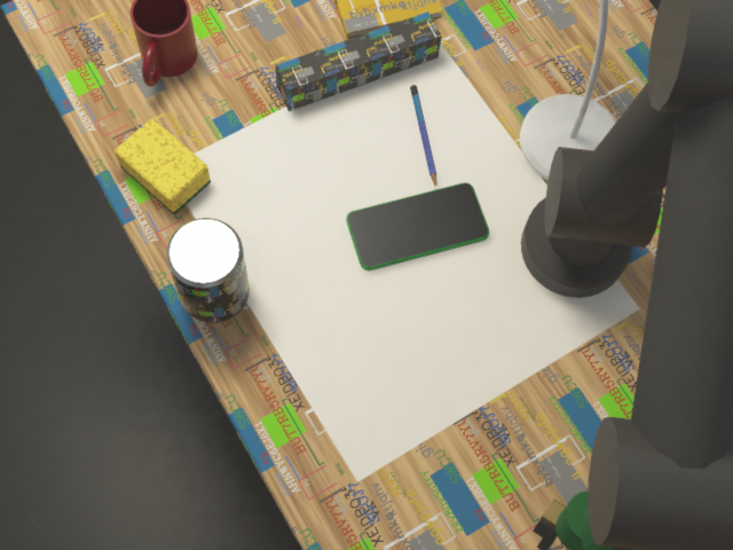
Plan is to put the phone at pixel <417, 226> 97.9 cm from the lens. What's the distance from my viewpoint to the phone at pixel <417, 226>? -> 117 cm
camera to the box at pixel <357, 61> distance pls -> 120.2 cm
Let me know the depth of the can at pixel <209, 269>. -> 103.2 cm
